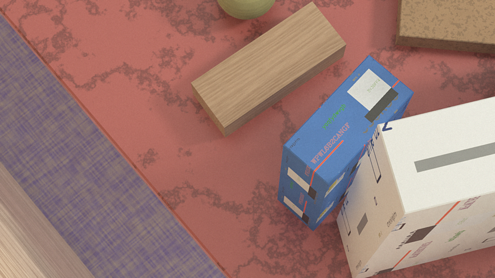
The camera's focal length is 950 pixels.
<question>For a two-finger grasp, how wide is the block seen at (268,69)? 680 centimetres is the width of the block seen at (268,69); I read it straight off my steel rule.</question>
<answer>680 centimetres can't be right. It looks like about 5.6 centimetres.</answer>
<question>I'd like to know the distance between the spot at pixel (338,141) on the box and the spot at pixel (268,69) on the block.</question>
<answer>18.6 centimetres</answer>
